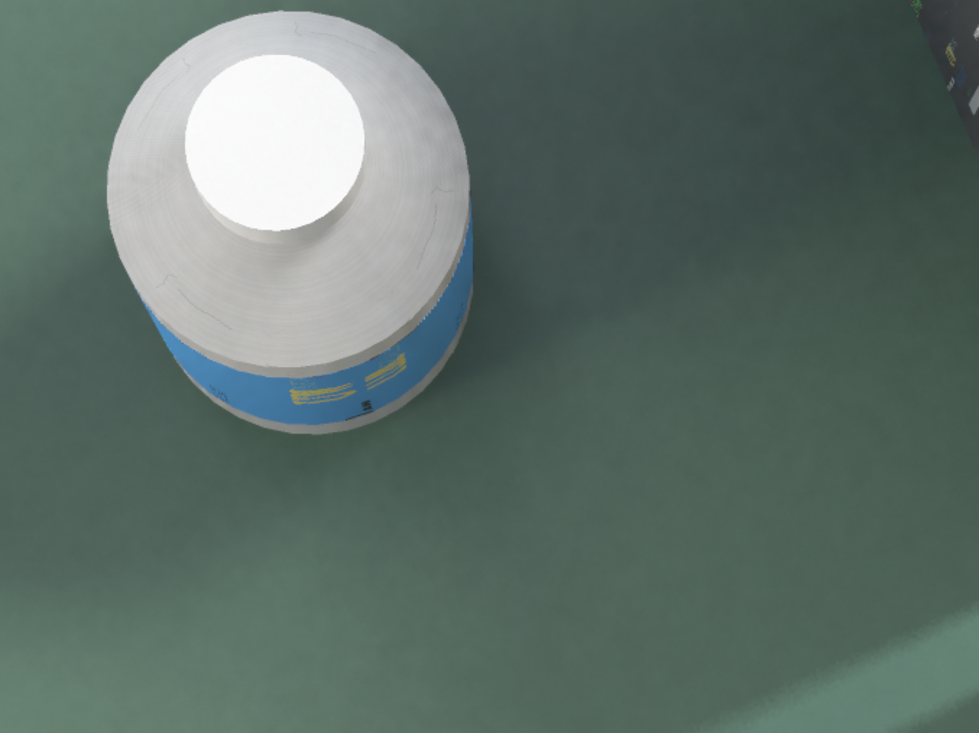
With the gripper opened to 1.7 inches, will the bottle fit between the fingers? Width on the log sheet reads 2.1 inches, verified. no
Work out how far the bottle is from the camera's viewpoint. The camera is 22 inches from the bottle.
